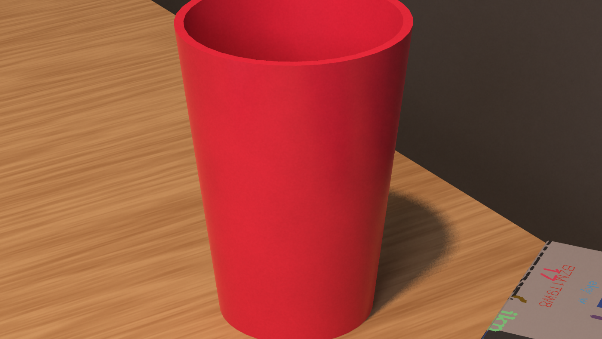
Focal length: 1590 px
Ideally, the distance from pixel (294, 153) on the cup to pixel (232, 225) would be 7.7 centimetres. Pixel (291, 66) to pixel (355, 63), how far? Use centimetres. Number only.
1.9
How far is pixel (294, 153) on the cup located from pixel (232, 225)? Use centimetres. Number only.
3.7
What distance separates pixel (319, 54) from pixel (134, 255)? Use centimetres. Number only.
10.2
